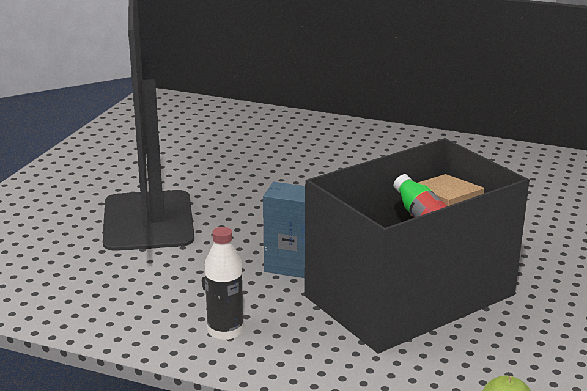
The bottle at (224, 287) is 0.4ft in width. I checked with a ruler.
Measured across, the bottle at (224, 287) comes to 0.4ft.
